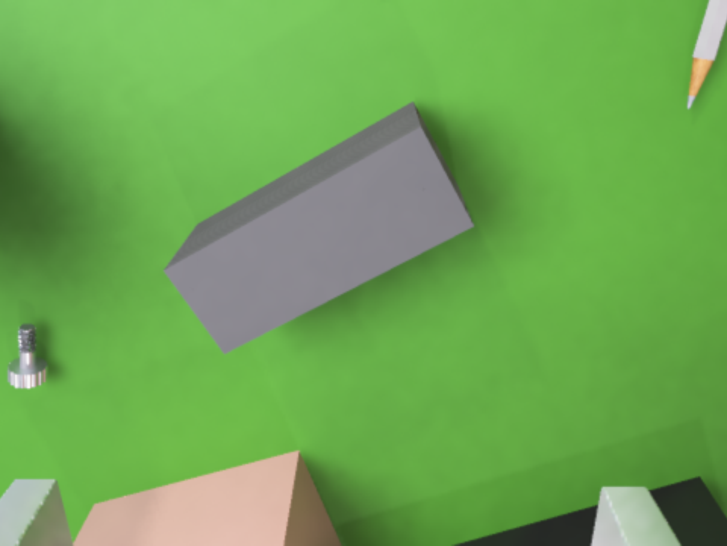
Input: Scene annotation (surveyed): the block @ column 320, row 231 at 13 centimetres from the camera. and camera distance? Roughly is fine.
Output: The camera is 13 centimetres from the block @ column 320, row 231.
